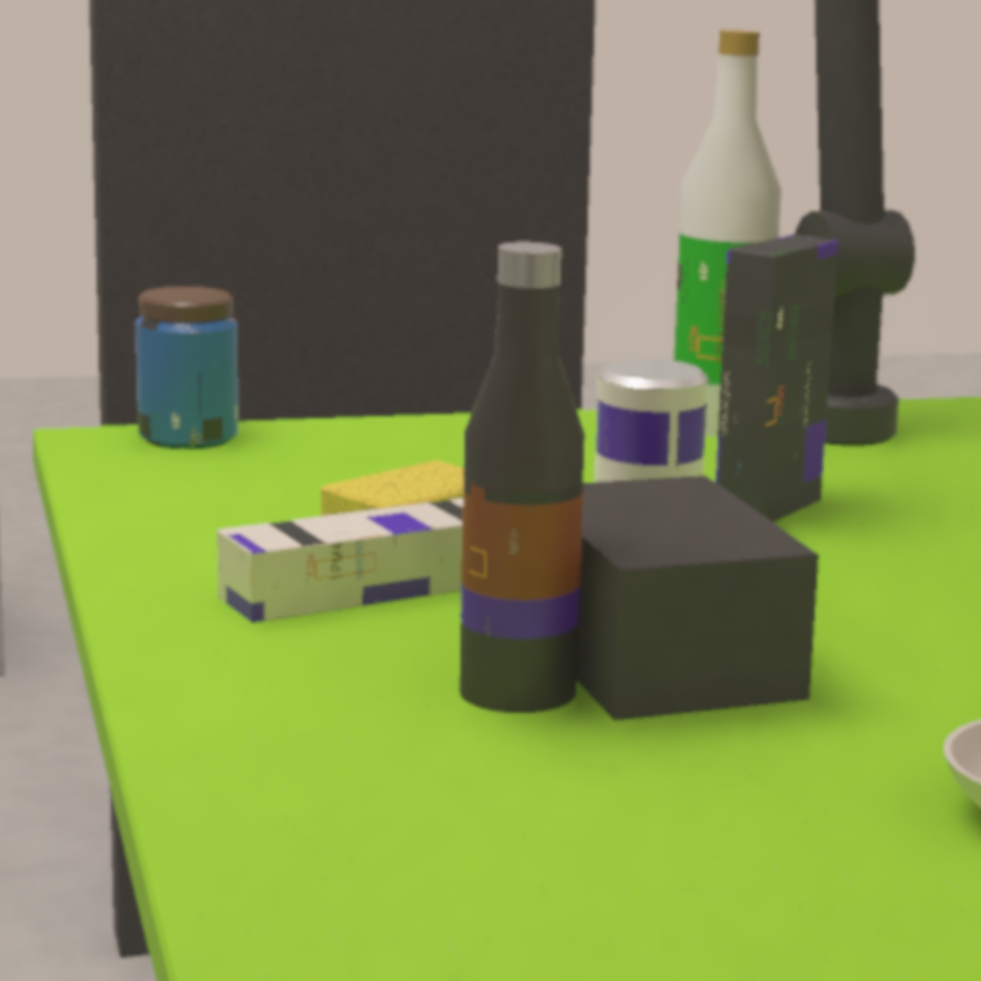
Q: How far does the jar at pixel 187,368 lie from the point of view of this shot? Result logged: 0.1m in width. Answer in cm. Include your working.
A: Real size ~ 10.0 cm, as given
Edge pixels: (137, 367), (236, 367)
Size in the image = 236 - 137 = 99 px
Focal length ~ 2190 px
Distance = focal length * real size / size in the image = 2190 * 10.0 / 99 = 221.2 cm
